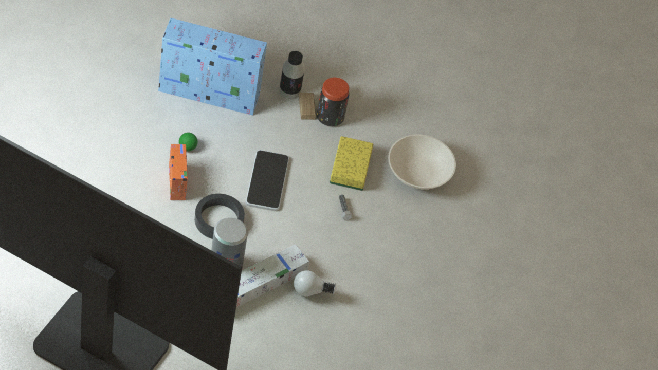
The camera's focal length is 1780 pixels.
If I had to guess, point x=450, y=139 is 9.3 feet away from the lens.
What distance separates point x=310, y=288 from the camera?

11.4 feet

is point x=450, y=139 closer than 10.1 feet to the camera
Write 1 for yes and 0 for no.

0

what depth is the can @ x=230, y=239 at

11.3 feet

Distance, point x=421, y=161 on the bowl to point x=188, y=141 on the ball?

1.6 feet

